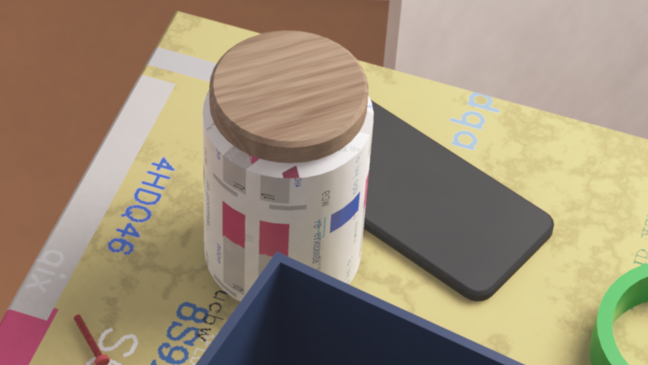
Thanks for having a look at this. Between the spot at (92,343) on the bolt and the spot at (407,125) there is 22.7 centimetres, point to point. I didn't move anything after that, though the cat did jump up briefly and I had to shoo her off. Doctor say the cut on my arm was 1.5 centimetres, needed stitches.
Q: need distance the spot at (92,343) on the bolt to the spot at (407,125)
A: 22.7 centimetres.
